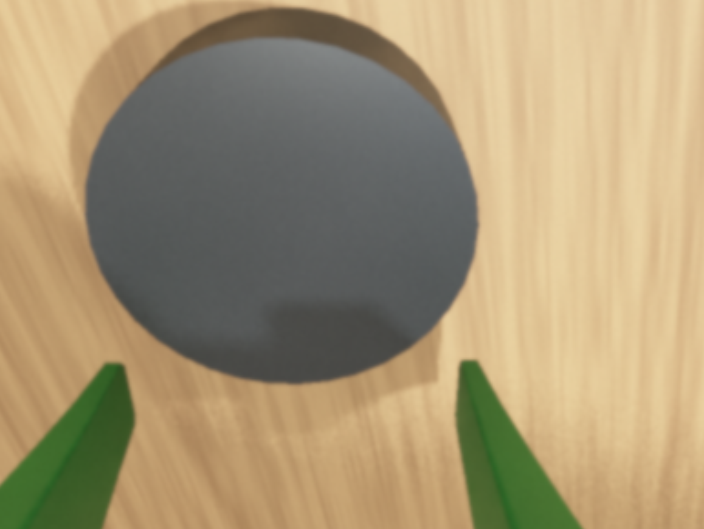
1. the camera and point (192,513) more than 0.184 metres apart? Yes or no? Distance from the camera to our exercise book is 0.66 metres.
no
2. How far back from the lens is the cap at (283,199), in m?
about 0.088 metres
